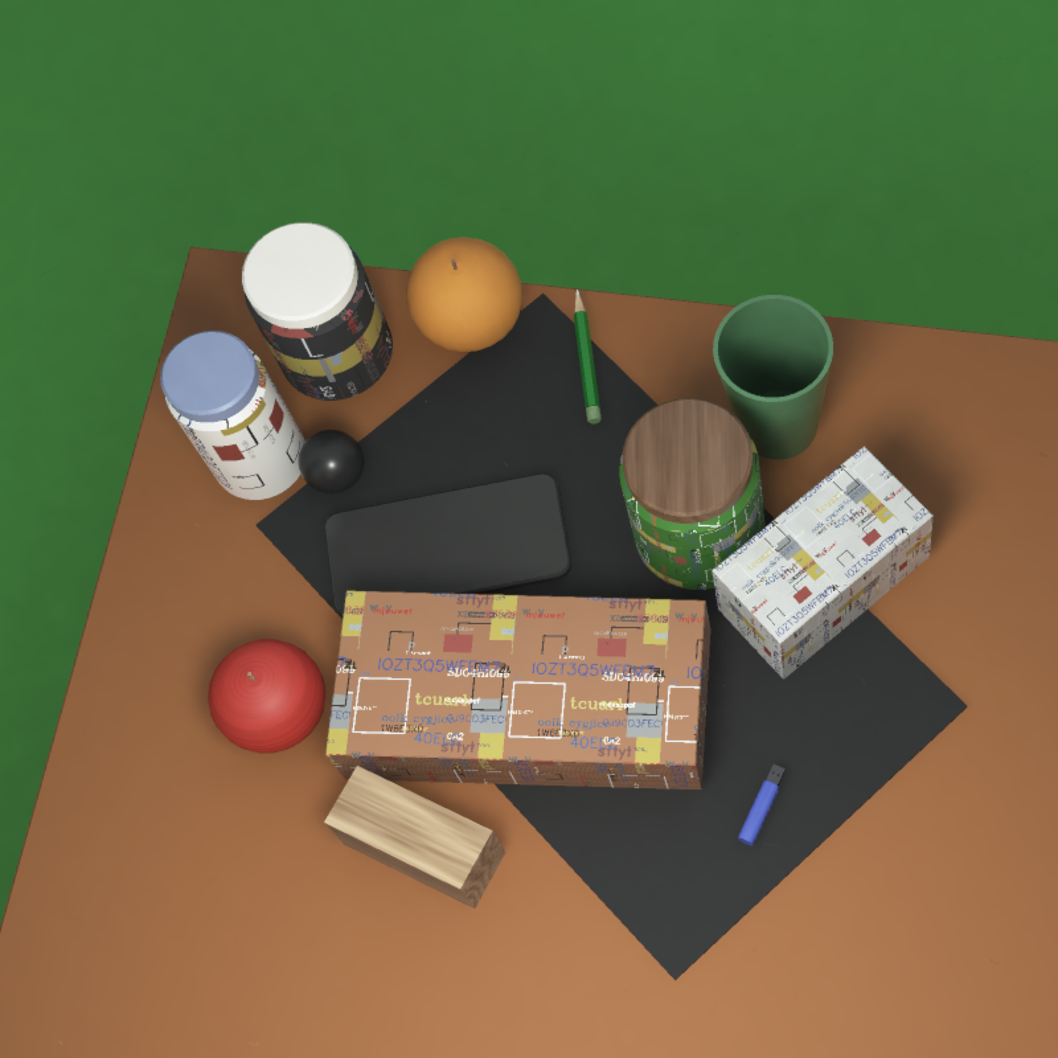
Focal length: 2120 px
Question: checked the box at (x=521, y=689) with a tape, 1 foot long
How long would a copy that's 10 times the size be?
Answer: 10 feet

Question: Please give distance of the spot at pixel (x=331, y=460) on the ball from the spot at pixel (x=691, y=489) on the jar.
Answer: 1.1 feet

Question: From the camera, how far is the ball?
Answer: 6 feet

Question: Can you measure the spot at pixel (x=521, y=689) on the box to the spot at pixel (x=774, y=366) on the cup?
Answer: 1.2 feet

